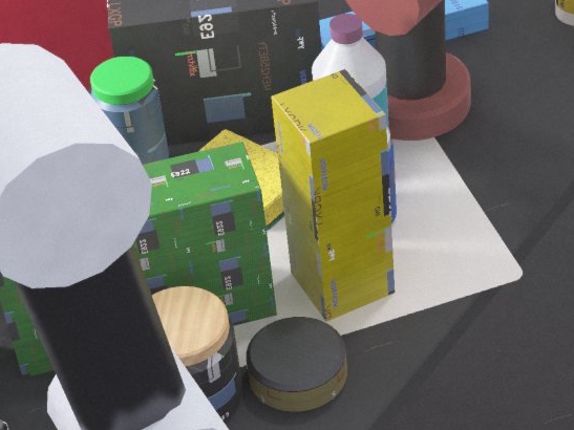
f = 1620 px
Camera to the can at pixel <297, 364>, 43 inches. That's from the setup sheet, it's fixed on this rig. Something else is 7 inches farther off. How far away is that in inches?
50
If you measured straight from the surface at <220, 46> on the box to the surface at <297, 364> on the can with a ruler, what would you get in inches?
11.3
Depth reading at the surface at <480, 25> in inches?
54.6
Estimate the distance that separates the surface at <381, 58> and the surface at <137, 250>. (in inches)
10.1
